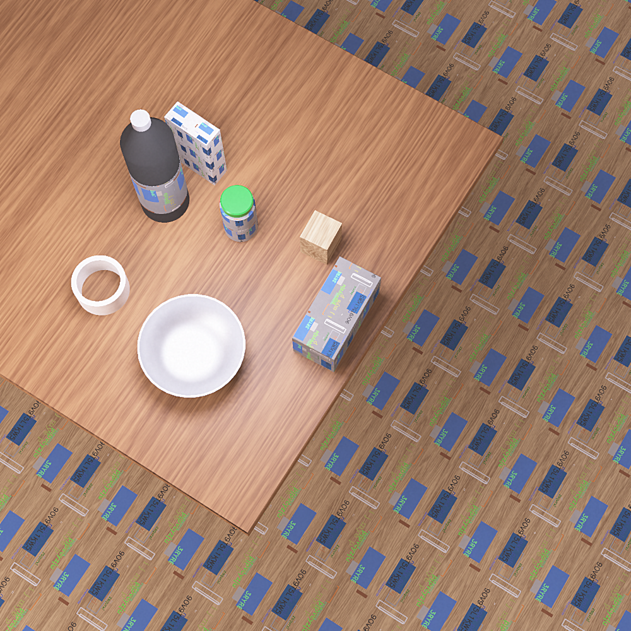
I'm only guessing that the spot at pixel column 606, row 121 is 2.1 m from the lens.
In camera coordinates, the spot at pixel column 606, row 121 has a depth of 2.94 m.
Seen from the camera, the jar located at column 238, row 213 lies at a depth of 2 m.
